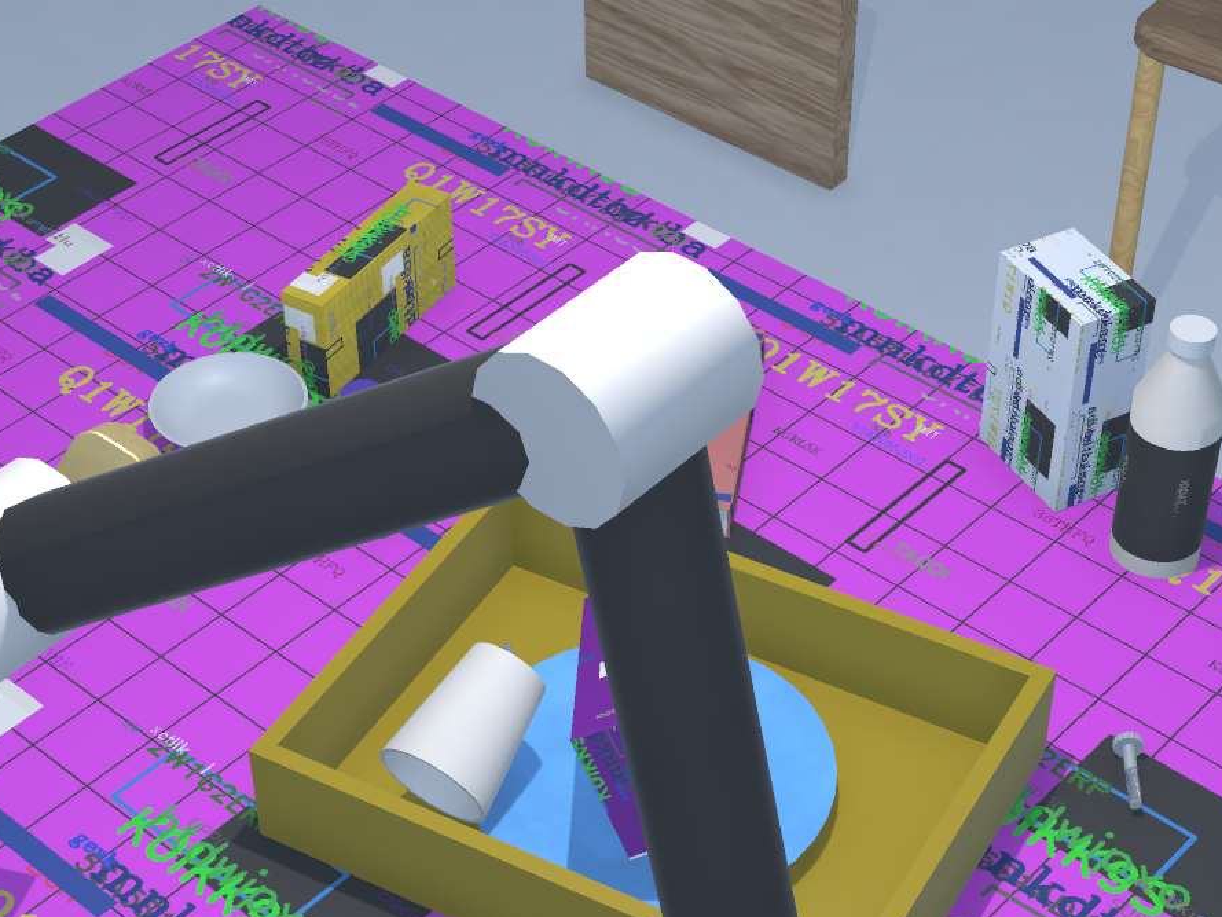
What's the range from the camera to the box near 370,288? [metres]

The depth is 1.93m.

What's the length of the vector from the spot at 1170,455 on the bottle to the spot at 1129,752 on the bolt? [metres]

Close to 0.21m.

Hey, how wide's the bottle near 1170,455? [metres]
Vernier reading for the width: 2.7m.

2.7m can't be right. It looks like about 0.06m.

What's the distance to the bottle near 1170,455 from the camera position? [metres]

Looks like 1.7m.

